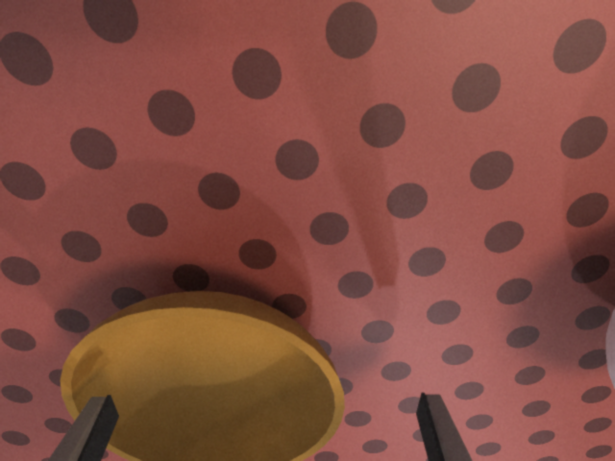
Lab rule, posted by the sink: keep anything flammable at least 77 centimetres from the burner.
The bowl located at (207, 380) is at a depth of 14.9 centimetres.
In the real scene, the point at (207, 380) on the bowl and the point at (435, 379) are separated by 8.8 centimetres, point to point.
